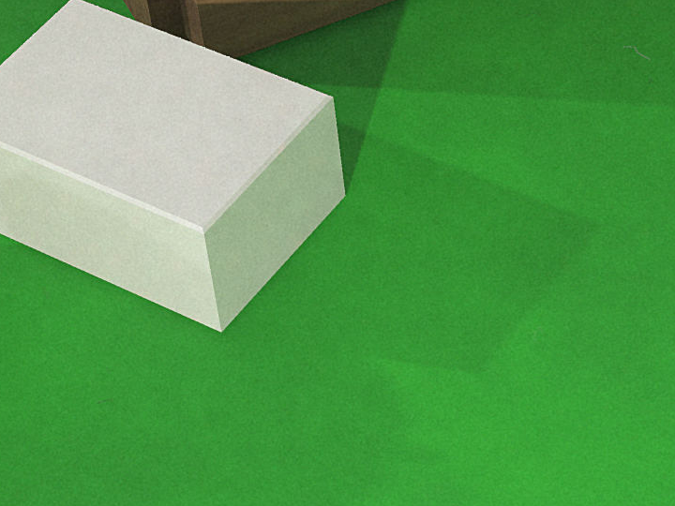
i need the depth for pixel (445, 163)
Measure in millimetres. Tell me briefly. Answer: The camera is 580 millimeters from pixel (445, 163).
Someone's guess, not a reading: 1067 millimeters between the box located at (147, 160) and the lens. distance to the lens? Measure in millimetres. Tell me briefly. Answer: Estimated at 544 millimeters.
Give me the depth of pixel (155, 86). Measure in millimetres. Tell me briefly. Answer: Roughly 560 millimeters.
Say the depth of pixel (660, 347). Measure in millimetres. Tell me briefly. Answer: Looks like 536 millimeters.
